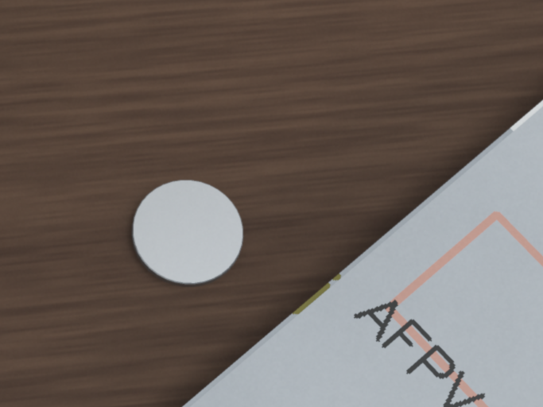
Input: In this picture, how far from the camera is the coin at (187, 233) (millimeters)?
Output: 392
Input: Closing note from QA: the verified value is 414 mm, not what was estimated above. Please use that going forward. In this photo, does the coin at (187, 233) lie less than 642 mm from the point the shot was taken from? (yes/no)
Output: yes
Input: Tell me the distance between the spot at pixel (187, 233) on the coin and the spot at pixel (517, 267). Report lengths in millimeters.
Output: 68
